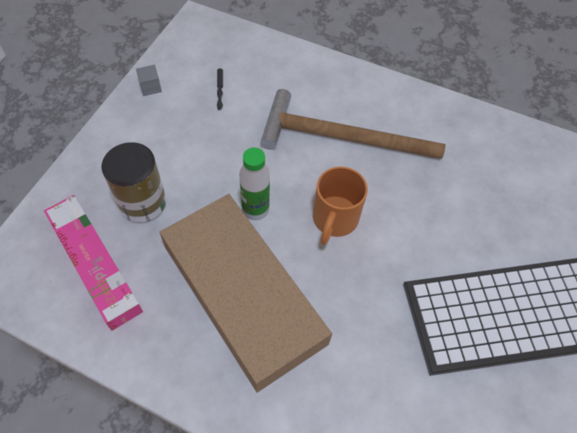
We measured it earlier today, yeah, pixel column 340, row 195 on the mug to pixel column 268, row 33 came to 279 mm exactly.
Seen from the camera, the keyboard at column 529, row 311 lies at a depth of 566 mm.
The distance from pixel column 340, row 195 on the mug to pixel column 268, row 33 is 279 mm.
